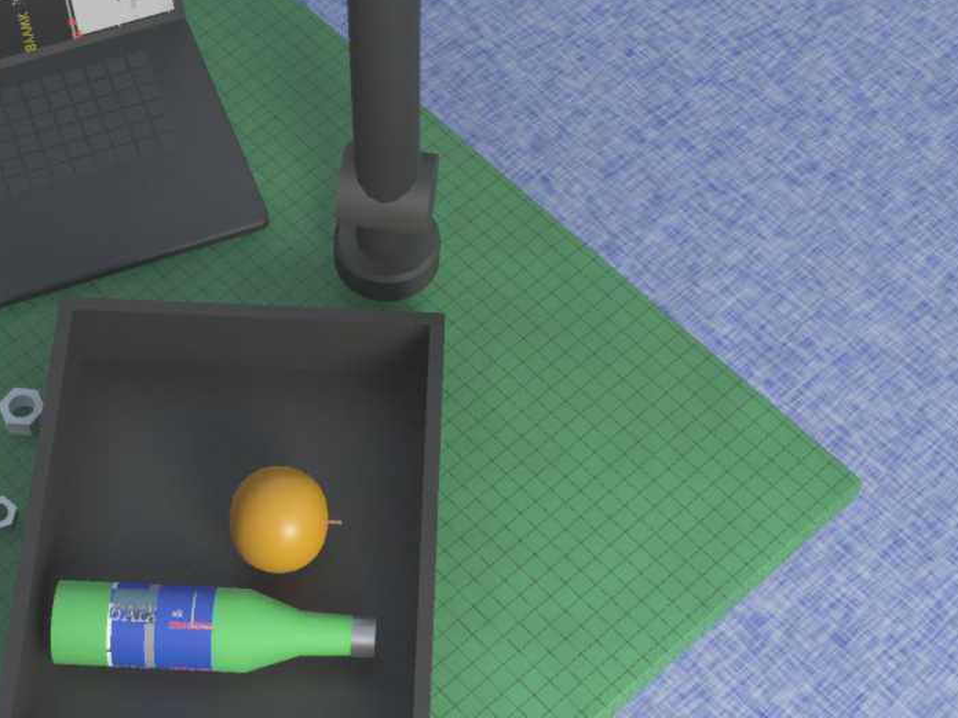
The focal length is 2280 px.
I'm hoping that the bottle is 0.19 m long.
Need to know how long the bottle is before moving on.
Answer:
0.23 m.
